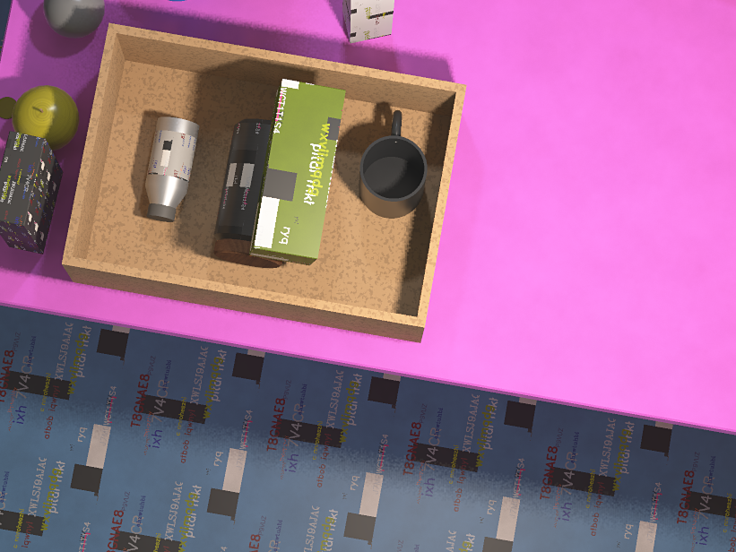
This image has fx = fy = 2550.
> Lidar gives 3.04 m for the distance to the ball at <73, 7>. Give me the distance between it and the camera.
3.04 m
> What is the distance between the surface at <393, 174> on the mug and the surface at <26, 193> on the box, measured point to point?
0.46 m
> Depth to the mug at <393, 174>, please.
3.08 m
